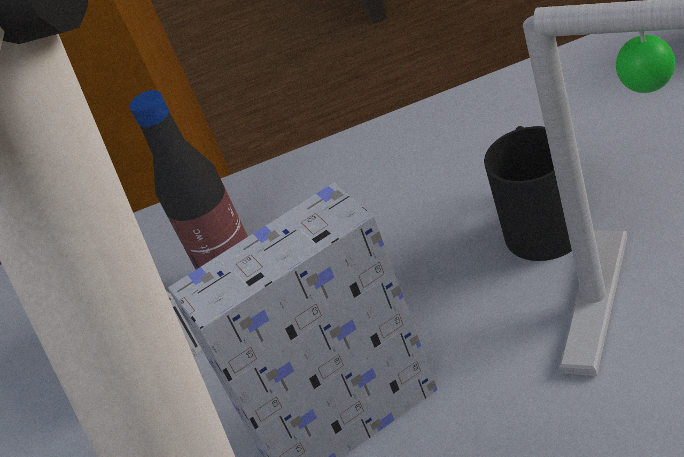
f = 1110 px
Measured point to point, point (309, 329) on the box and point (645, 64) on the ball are 30.6 cm apart.
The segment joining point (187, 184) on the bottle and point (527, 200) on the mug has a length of 30.3 cm.
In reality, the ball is 3.9 cm wide.
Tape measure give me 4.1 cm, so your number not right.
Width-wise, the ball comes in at 4.1 cm.
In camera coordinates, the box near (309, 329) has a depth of 87.5 cm.
